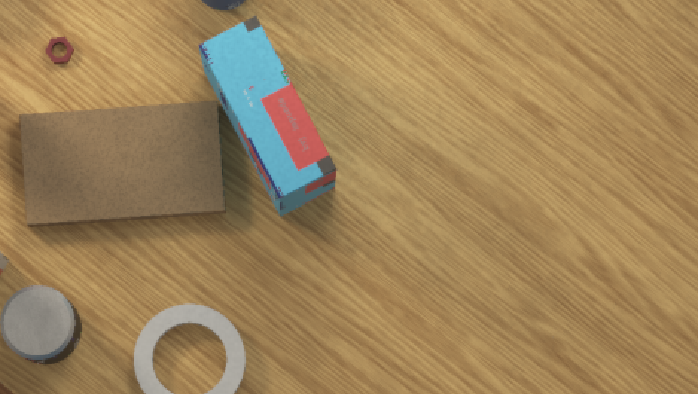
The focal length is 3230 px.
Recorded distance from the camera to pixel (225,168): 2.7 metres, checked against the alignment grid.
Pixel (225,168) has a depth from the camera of 2.7 metres.
